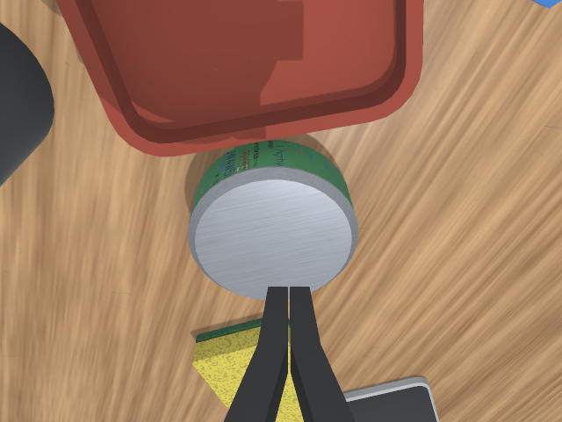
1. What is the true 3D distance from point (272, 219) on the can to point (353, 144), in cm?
6 centimeters
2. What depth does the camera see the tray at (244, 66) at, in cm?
19 centimeters
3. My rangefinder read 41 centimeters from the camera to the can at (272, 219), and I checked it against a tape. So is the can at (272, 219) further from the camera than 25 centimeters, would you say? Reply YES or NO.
YES
